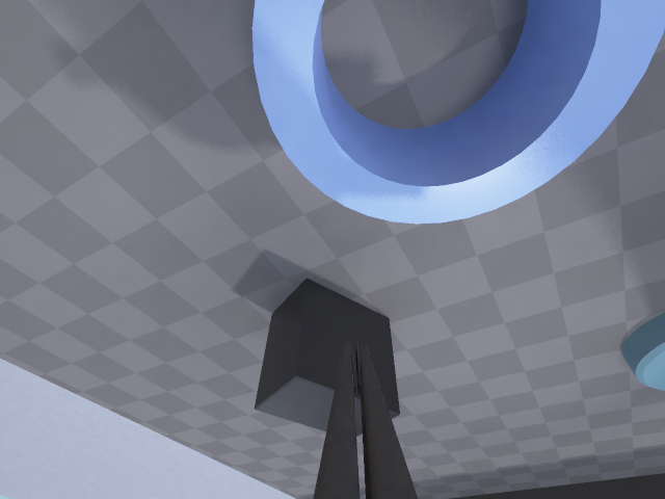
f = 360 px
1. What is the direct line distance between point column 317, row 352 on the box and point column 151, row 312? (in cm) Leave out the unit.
13.5
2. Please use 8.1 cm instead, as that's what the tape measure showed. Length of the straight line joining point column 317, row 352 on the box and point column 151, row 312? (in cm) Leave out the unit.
8.1
